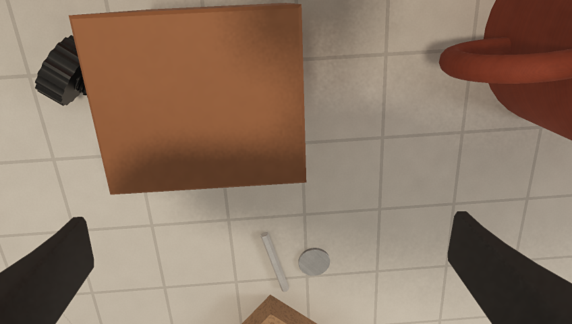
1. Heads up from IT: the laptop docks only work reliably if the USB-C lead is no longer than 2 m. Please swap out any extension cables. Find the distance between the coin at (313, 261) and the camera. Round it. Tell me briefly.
Depth: 0.23 m.
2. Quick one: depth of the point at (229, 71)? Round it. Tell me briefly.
Somewhere near 0.11 m.
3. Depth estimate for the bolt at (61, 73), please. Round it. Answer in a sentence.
The camera is 0.16 m from the bolt at (61, 73).
